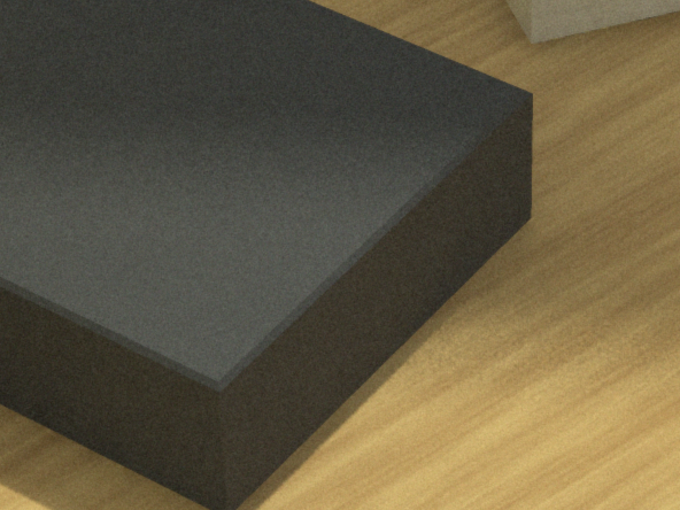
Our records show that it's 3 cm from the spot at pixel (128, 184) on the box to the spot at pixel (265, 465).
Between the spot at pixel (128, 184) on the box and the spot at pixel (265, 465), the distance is 3 cm.
